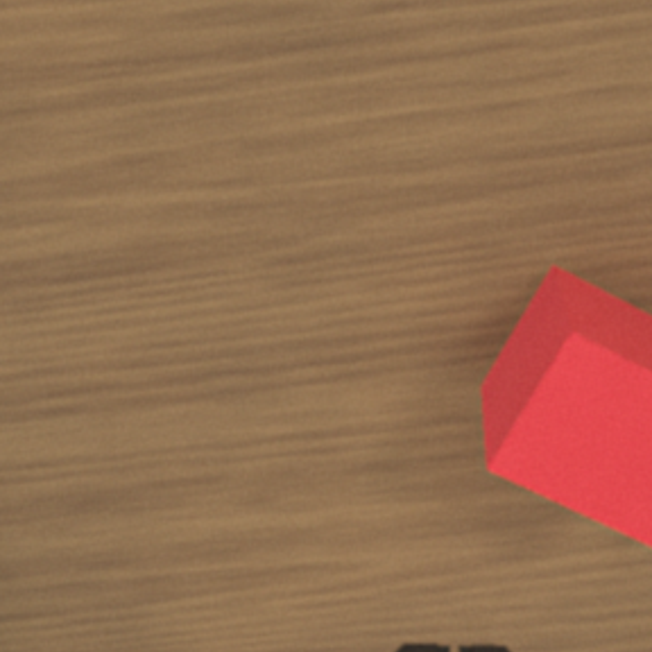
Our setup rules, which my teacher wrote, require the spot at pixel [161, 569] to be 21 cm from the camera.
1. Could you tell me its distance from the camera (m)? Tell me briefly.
Approximately 0.286 meters.
